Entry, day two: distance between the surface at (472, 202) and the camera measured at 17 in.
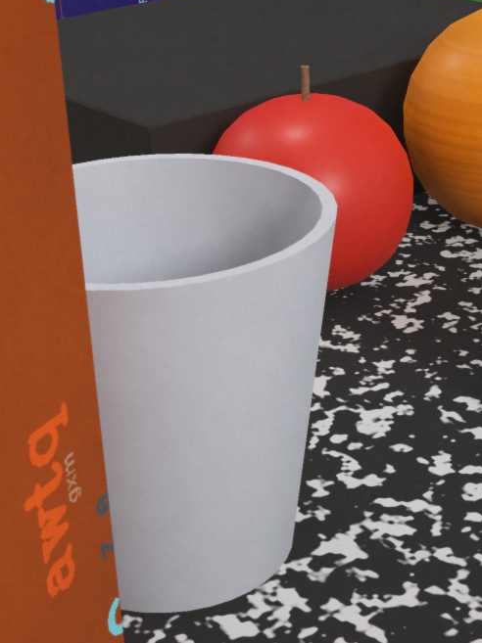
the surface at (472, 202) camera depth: 17 in.
